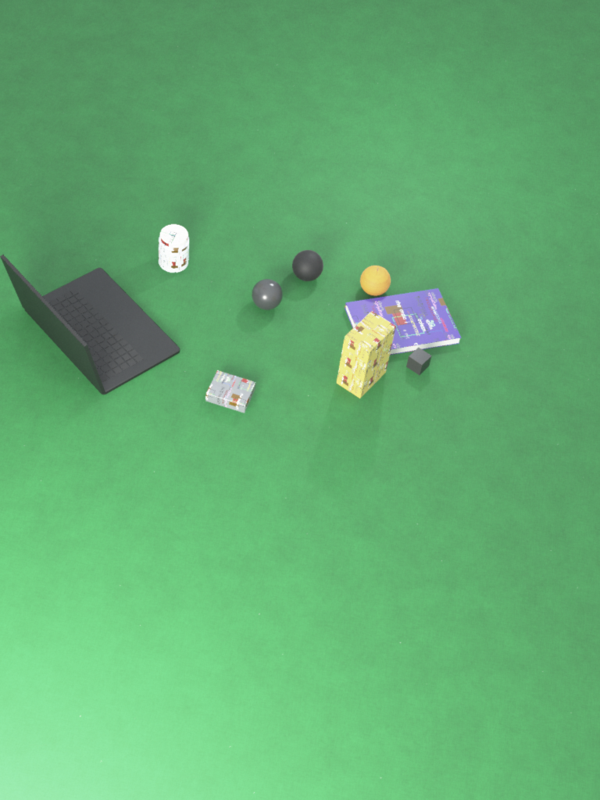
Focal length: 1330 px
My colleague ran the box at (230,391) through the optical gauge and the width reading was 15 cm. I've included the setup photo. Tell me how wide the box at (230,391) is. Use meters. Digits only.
0.15
